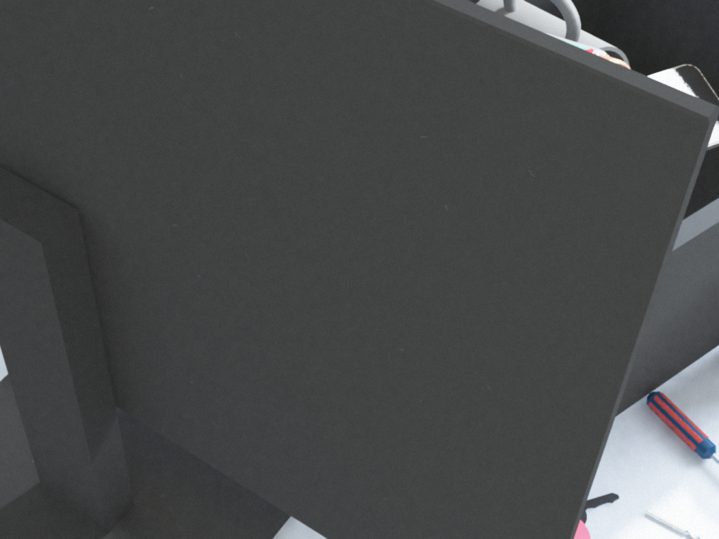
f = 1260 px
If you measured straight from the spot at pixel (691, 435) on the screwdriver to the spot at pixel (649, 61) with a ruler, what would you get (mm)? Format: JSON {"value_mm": 357}
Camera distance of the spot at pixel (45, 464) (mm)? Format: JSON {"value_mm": 760}
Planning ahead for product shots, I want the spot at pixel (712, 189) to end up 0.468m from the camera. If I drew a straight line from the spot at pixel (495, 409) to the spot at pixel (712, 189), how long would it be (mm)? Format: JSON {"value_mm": 568}
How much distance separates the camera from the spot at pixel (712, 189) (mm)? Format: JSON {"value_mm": 1002}
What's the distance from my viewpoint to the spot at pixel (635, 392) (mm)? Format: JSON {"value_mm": 854}
